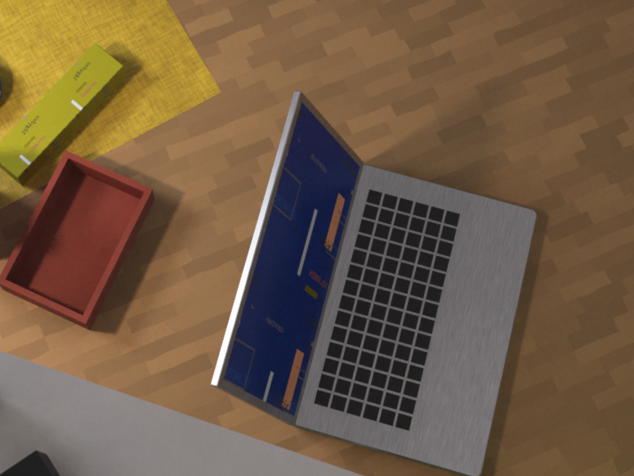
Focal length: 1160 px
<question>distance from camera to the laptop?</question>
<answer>I'd say 1.35m.</answer>
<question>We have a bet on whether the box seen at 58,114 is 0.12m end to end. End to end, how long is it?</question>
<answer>Around 0.19m, longest side.</answer>
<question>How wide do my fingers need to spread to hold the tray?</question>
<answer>I'd put it at 0.12m.</answer>
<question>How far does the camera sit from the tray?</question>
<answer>Looks like 1.38m.</answer>
